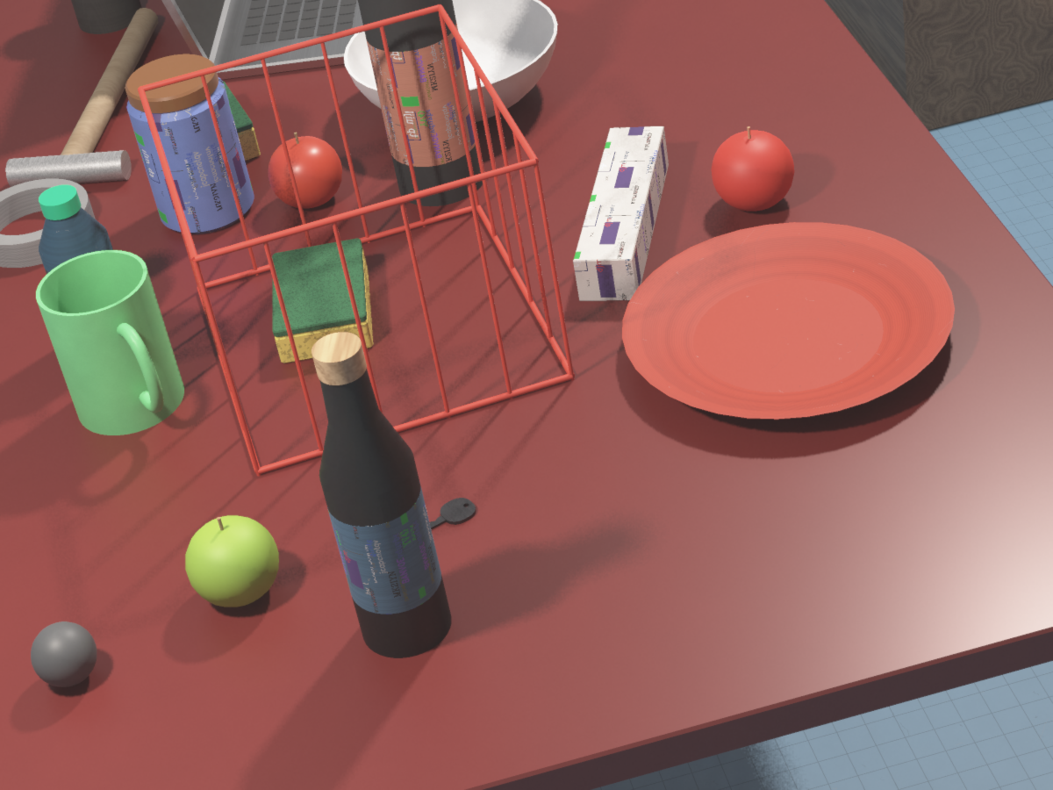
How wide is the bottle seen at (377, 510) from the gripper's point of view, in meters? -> 0.06 m.
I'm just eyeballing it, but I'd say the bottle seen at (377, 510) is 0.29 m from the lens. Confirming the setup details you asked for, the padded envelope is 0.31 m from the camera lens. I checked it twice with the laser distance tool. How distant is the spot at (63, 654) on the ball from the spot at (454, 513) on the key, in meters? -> 0.28 m.
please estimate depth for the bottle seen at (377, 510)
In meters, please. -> 1.27 m.
